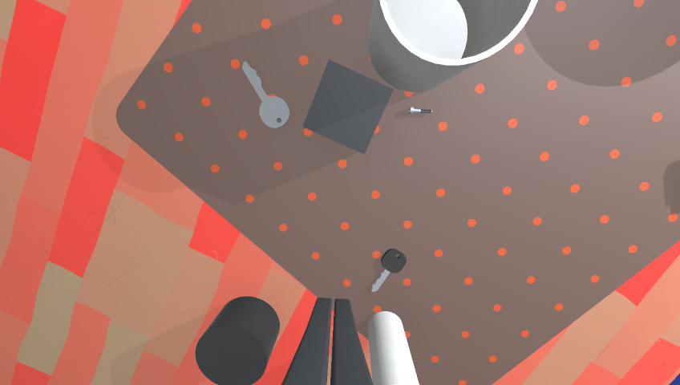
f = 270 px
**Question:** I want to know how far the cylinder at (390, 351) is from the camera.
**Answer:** 20.5 cm

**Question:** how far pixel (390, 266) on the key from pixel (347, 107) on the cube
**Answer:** 14.3 cm

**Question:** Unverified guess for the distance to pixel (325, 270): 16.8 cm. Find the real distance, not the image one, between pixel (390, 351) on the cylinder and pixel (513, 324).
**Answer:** 13 cm

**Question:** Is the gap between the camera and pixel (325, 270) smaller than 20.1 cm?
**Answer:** no

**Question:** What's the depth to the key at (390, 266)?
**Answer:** 24 cm

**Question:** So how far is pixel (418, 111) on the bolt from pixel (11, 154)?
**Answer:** 35 cm

